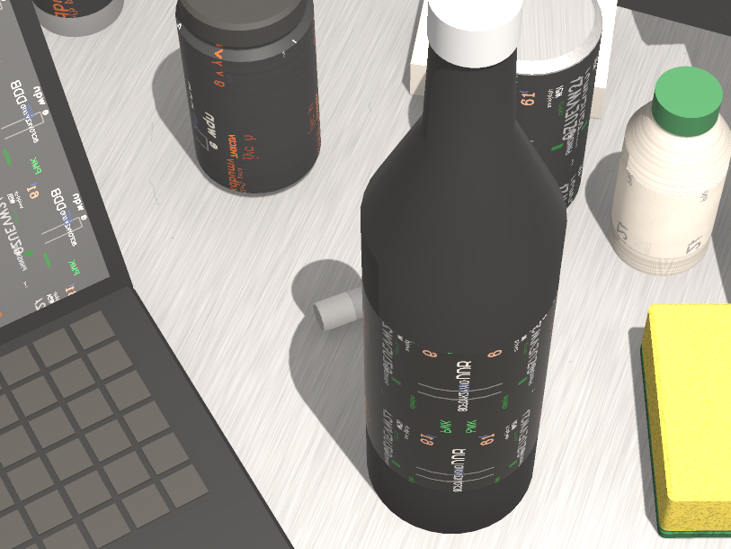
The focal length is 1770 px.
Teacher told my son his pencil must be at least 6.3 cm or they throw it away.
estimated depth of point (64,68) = 94 cm
